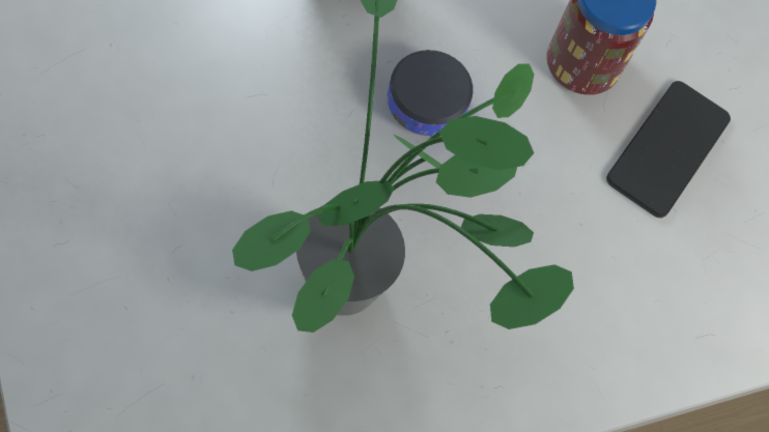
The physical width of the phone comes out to 7 cm.
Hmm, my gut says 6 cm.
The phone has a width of 7 cm.
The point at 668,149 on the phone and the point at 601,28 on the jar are 17 cm apart.
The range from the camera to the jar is 119 cm.
